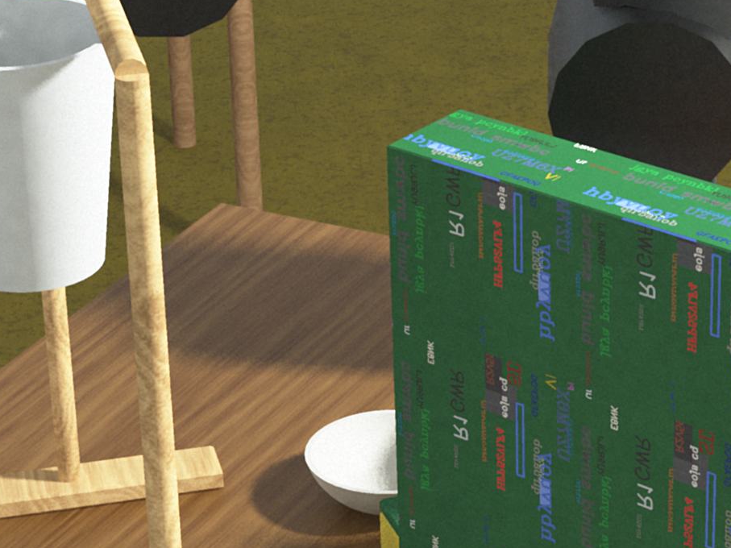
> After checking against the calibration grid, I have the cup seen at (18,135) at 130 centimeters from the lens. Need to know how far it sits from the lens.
130 centimeters
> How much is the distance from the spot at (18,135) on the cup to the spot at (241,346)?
about 75.6 centimeters
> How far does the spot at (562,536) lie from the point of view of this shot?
about 155.6 centimeters
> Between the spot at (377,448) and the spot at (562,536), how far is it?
about 34.1 centimeters
